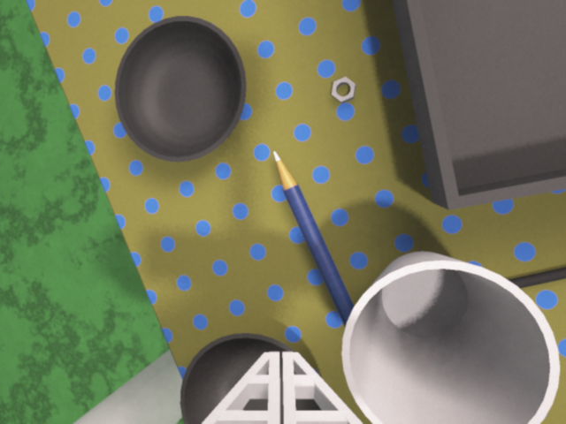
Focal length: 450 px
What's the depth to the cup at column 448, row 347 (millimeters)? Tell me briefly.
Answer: I'd estimate 252 mm.
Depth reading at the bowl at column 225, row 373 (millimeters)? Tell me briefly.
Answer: 300 mm.
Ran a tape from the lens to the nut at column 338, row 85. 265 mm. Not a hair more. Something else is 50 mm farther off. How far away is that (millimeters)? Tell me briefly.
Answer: That comes to 315 mm.
